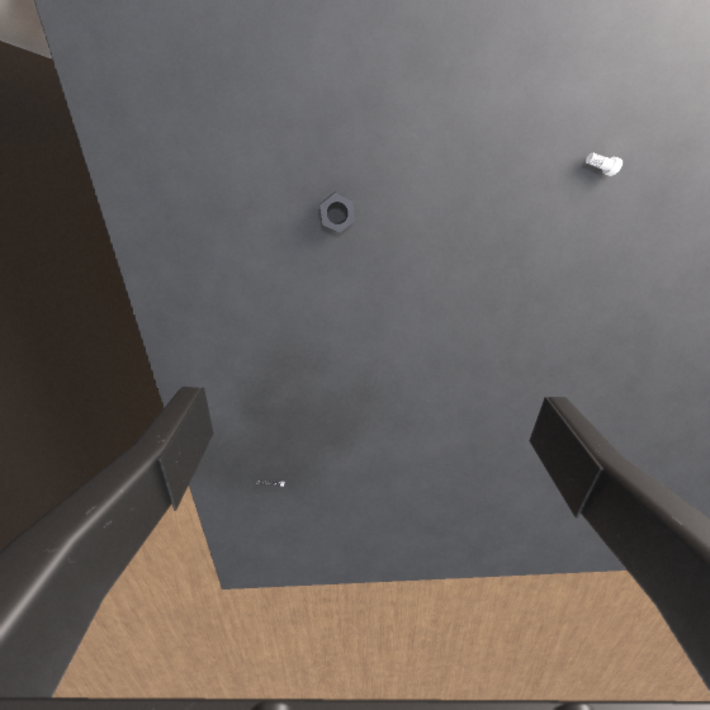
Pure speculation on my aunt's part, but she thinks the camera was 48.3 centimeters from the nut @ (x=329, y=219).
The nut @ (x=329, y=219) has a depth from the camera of 36.3 centimeters.
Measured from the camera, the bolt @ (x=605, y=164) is 35.3 centimeters away.
